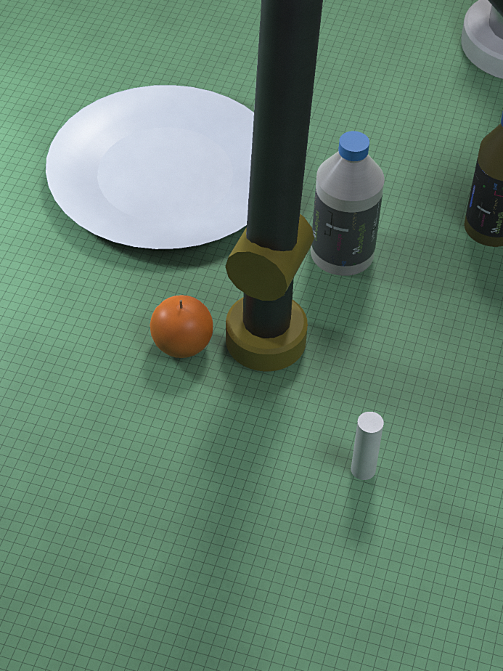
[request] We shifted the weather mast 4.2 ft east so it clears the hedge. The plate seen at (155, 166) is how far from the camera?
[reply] 5.1 ft.
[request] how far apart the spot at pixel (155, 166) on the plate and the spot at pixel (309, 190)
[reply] 0.6 ft.
